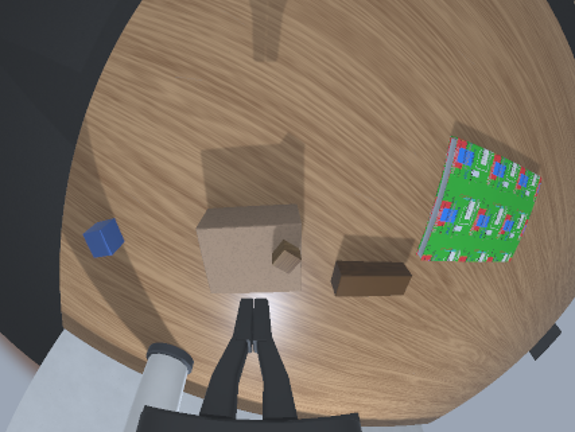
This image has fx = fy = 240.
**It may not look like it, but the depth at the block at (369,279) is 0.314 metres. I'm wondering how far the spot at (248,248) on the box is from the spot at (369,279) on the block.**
Straight line: 0.174 metres.

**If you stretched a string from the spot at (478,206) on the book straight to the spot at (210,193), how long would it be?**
It comes to 0.397 metres.

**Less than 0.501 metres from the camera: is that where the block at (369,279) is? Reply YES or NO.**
YES

